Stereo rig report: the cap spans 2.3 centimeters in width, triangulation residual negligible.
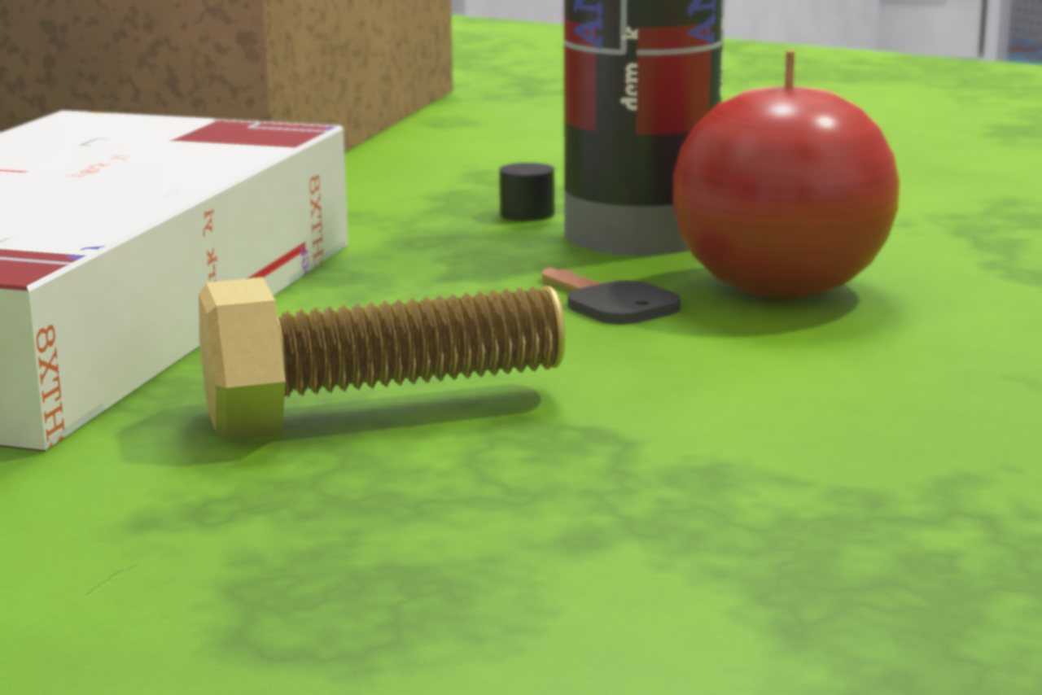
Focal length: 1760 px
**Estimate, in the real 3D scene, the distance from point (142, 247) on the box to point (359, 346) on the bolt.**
About 8.1 centimeters

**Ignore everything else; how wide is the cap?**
2.3 centimeters

